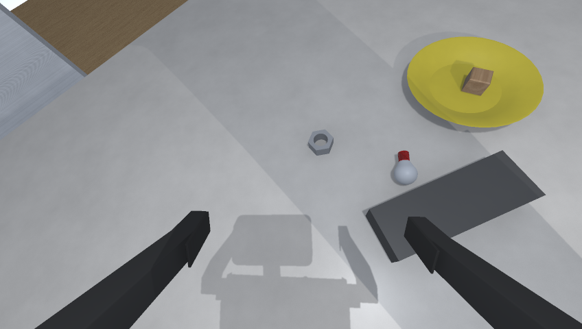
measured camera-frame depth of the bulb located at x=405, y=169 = 11.5 inches
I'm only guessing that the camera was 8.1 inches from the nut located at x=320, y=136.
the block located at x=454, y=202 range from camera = 10.3 inches
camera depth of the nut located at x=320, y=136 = 13.9 inches
